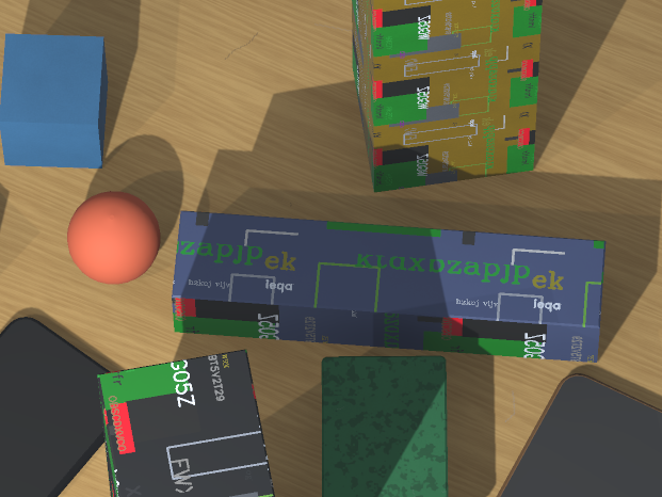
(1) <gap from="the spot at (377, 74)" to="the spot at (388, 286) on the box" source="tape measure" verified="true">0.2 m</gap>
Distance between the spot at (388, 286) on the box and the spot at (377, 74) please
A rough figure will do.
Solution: No need to estimate: it's 0.2 m.
